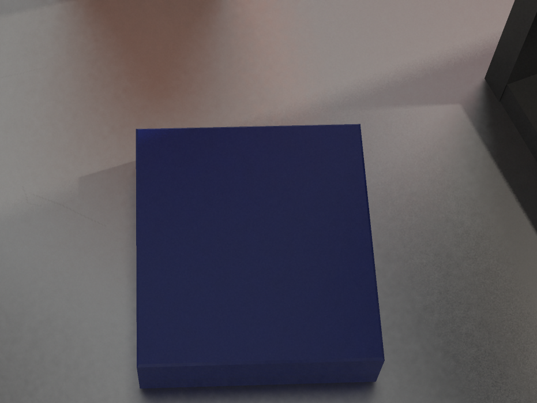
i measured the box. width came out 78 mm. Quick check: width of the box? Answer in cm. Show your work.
Real size = 7.8 cm (given)
So the width is 7.8 cm.
